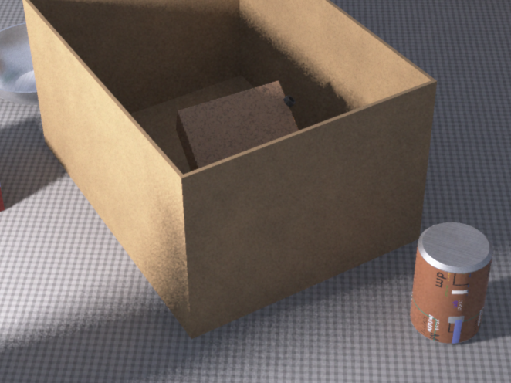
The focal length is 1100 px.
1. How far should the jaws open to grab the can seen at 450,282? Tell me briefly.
The width of the can seen at 450,282 is 73 mm.
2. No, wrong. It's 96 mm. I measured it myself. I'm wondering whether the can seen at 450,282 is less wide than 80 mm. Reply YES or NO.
NO.
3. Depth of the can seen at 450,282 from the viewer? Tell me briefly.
The camera sees the can seen at 450,282 at a depth of 1440 mm.
